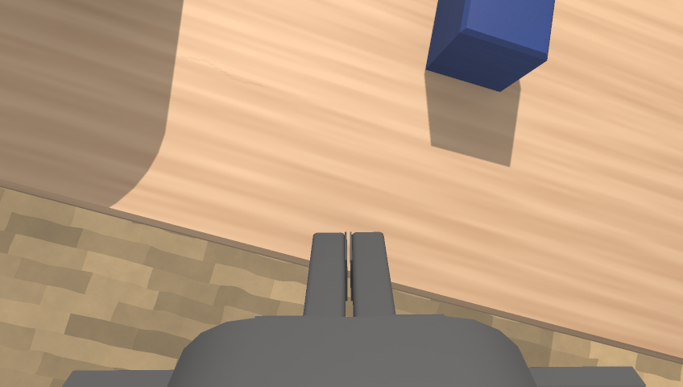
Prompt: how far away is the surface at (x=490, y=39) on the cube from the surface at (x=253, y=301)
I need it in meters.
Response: 0.797 m

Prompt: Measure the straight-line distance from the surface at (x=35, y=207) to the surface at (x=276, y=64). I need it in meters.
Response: 0.844 m

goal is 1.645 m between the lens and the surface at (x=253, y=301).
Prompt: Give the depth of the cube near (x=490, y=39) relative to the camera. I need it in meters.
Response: 0.15 m

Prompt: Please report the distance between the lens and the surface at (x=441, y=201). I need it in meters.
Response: 0.173 m

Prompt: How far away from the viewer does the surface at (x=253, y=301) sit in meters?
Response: 0.87 m

